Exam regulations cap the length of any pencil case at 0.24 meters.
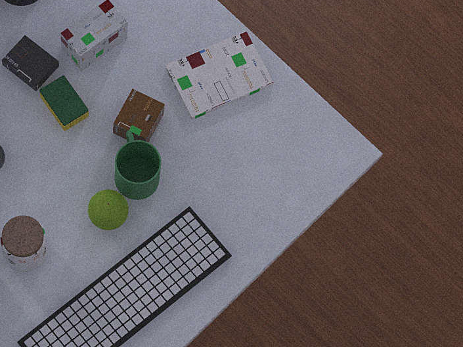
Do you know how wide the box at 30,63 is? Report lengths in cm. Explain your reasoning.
Distance ≈ 296.4 cm
Endpoints: (12, 48), (48, 77)
Apparent span = √((48 − 12)² + (77 − 48)²) = 46 px
Focal length ≈ 1440 px
True span = distance × apparent span ÷ focal length = 296.4 × 46 ÷ 1440 = 9.5 cm
